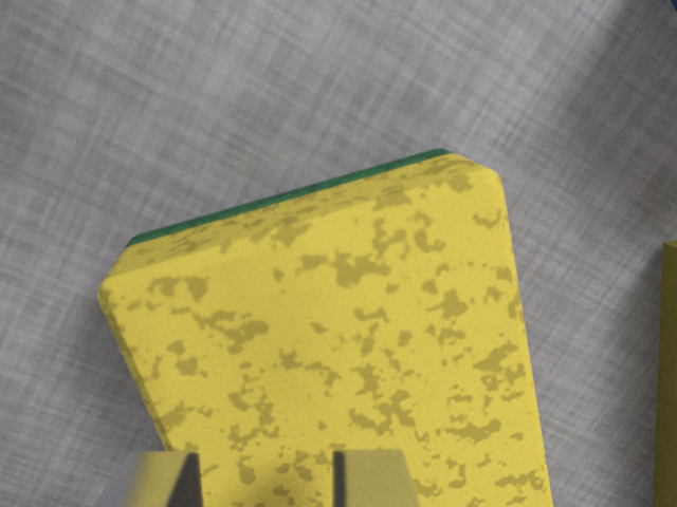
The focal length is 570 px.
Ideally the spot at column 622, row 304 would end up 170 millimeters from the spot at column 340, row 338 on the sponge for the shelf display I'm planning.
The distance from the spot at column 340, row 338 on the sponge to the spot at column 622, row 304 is 73 millimeters.
